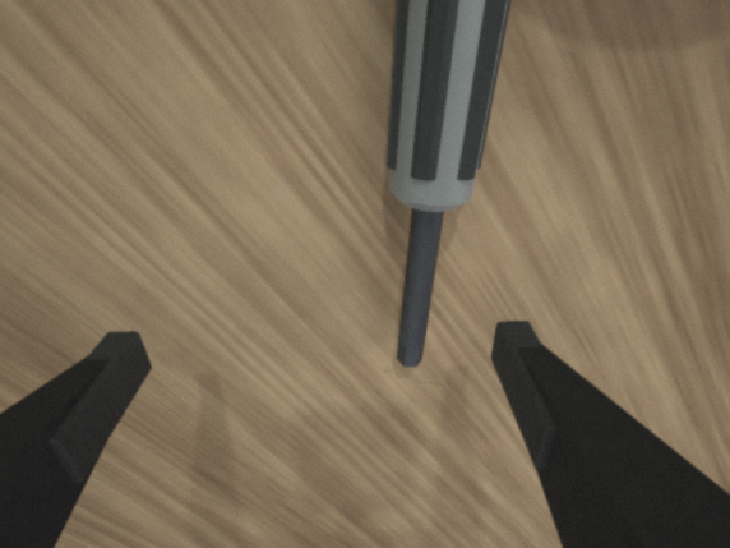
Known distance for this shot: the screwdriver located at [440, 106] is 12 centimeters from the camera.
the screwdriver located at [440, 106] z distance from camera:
12 centimeters.
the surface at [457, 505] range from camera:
28.8 centimeters.
